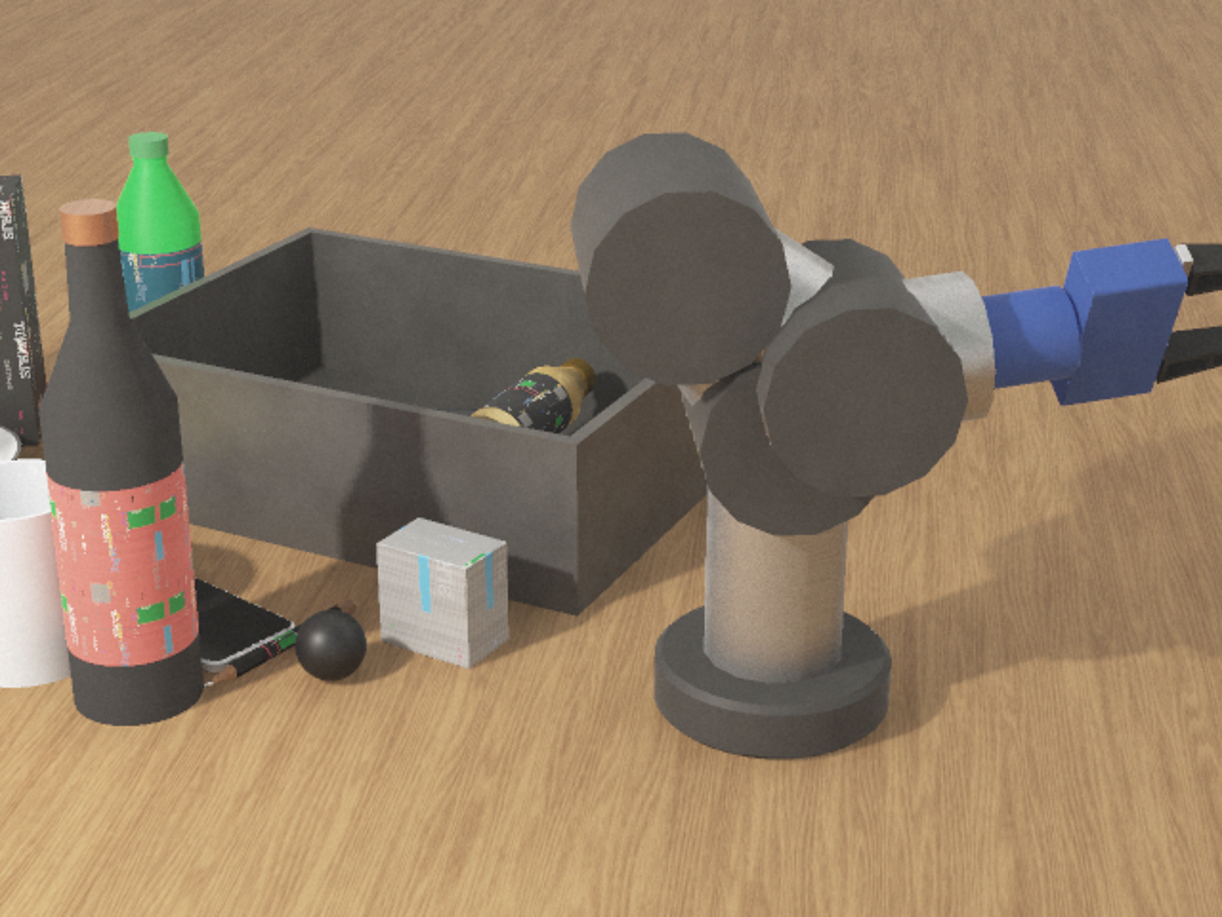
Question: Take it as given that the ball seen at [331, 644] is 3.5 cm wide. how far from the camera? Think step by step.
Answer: True size ≈ 3.5 cm (from the question)
Edges: (299, 660), (362, 629)
Apparent size = √((362 − 299)² + (660 − 629)²) = 70 px
Focal length ≈ 2020 px
Distance from the camera = focal length × true size / apparent size = 2020 × 3.5 / 70 = 101.0 cm
